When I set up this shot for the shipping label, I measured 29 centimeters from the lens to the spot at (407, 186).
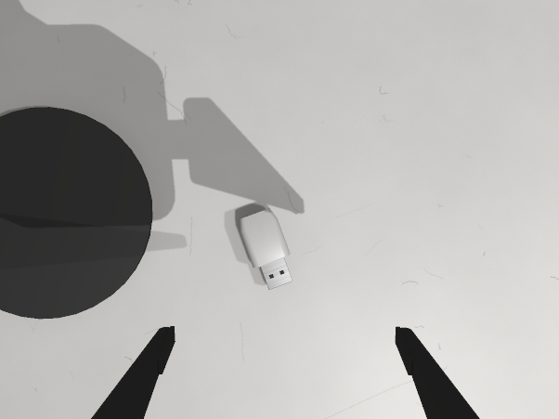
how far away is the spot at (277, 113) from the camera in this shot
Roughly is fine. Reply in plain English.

Depth: 29 centimeters.

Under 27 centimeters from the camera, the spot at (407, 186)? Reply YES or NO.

NO

